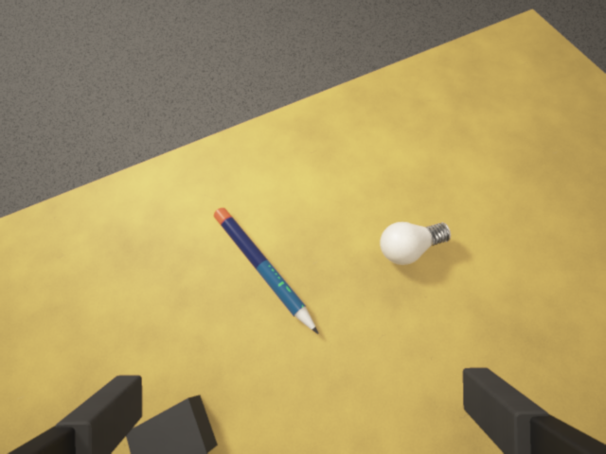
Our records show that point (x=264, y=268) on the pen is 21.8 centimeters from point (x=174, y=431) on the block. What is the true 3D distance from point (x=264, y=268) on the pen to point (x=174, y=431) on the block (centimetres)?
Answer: 21.8 centimeters
